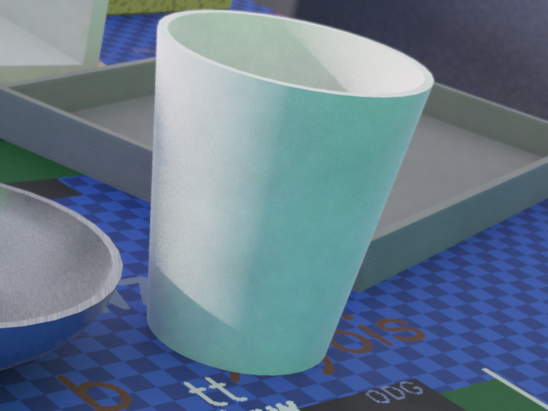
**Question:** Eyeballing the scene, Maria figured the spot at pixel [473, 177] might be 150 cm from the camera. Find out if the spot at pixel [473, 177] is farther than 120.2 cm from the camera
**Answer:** nope

